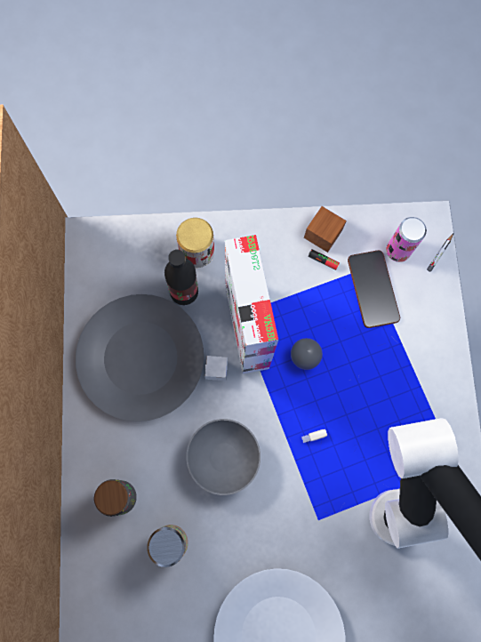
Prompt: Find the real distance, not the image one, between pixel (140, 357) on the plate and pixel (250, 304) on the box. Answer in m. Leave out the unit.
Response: 0.37

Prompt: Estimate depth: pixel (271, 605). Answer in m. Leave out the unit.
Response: 1.42

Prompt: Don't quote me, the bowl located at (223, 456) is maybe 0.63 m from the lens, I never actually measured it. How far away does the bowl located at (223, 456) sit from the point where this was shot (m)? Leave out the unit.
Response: 1.48

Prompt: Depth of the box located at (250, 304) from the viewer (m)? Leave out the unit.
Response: 1.24

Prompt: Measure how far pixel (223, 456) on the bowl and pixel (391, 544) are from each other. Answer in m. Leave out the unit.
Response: 0.35

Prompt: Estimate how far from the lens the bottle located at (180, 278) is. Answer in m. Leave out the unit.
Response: 1.39

